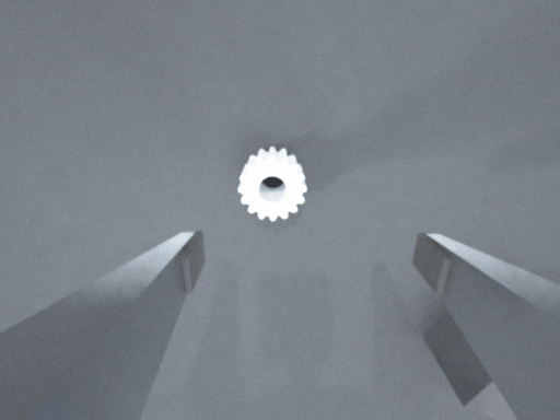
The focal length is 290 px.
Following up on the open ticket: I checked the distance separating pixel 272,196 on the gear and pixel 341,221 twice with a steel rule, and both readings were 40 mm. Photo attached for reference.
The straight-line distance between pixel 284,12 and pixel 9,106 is 121 mm.
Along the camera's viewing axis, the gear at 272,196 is 129 mm out.
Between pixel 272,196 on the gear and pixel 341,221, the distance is 40 mm.
